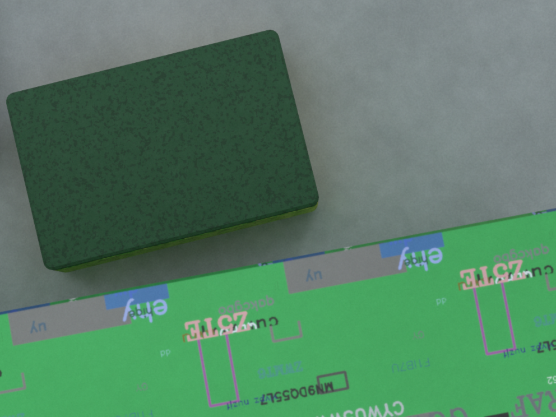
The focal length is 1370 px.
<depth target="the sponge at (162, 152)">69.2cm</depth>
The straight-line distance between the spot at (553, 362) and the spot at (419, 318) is 5.2cm.
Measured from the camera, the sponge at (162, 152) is 69.2cm away.
